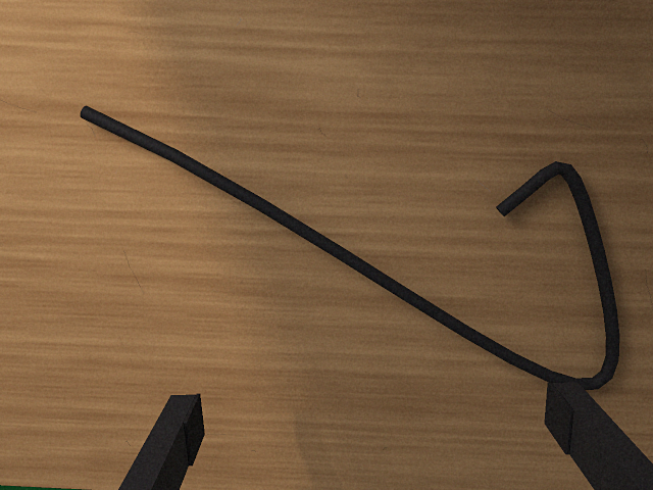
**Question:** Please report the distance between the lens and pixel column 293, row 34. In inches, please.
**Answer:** 9.3

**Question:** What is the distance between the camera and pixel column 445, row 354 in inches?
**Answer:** 10.8

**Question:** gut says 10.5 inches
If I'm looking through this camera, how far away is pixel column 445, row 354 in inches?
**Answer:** 10.8

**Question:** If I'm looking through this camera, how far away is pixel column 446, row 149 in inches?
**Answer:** 9.7

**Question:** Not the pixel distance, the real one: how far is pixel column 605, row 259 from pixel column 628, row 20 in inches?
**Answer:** 4.4

